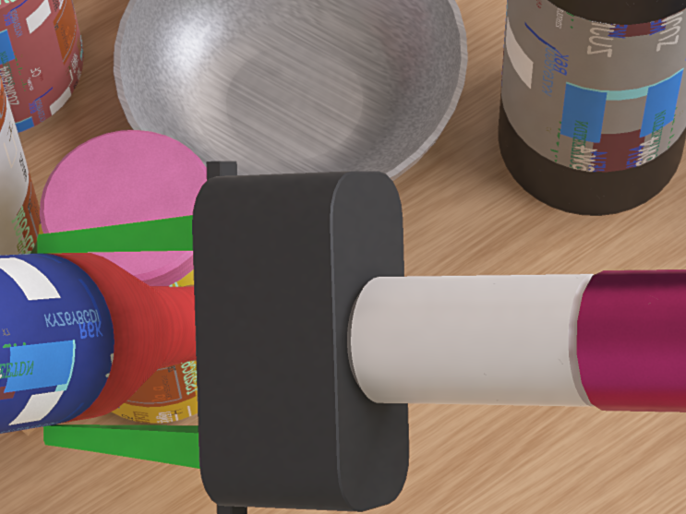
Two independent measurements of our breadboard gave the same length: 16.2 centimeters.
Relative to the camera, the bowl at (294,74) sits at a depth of 104.6 centimeters.
